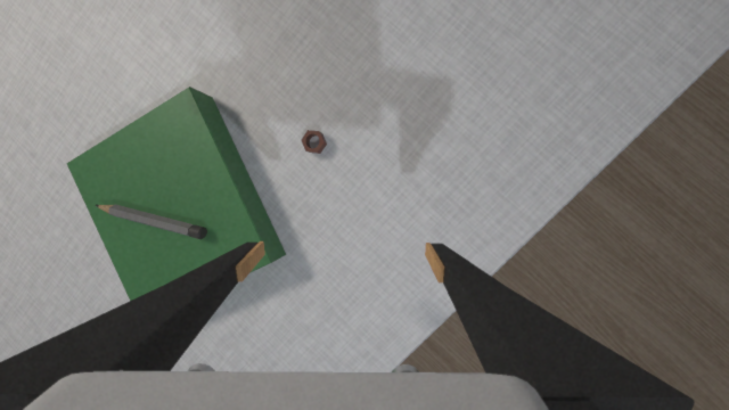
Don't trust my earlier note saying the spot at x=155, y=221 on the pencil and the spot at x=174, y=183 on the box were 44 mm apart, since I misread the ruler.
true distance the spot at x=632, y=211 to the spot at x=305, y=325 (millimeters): 959
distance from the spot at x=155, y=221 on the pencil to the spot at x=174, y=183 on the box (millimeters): 31
